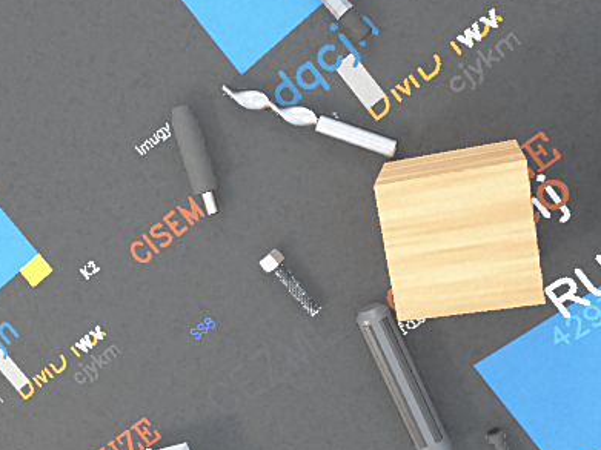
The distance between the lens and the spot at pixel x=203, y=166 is 35 cm.
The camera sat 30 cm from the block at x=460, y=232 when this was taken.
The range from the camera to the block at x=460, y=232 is 30 cm.
